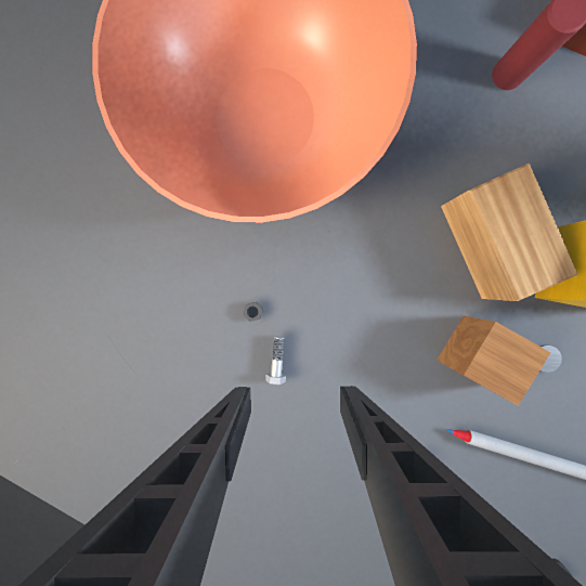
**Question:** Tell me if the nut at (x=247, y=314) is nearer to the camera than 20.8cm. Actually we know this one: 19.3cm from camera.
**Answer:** yep

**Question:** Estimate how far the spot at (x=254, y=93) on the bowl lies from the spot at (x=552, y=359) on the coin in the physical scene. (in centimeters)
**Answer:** about 24.8cm

